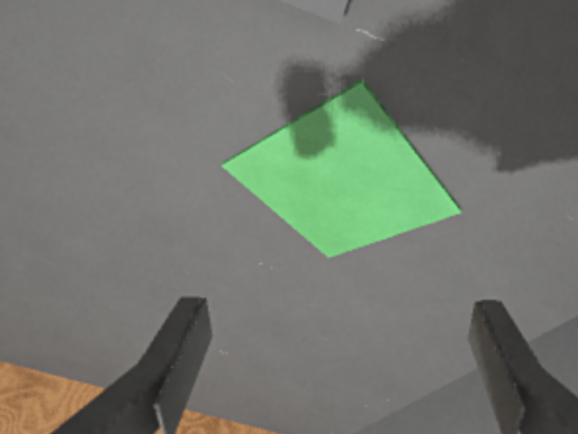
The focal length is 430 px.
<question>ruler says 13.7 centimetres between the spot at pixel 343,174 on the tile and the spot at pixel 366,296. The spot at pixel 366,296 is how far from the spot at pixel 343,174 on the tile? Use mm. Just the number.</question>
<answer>137</answer>
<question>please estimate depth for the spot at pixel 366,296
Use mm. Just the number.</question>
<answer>337</answer>
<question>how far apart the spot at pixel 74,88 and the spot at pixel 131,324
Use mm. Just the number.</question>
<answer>304</answer>
